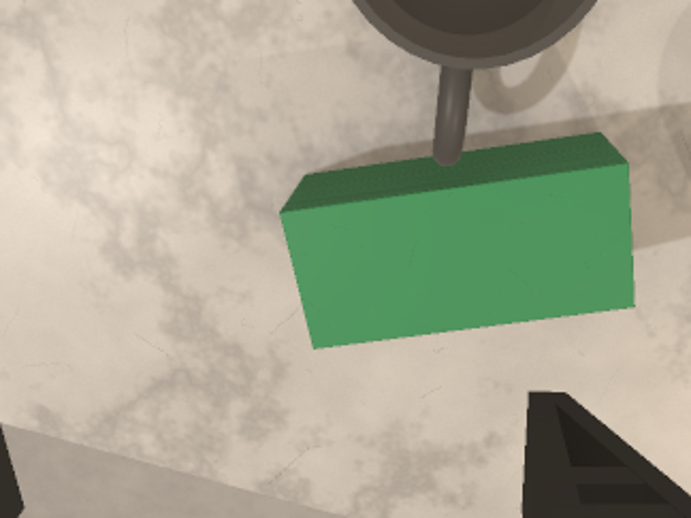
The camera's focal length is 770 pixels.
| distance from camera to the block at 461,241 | 27.3 centimetres. |
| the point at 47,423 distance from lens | 38.9 centimetres. |
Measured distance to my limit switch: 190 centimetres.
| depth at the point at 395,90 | 31.2 centimetres. |
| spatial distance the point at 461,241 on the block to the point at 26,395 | 23.2 centimetres. |
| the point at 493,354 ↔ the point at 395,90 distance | 12.5 centimetres. |
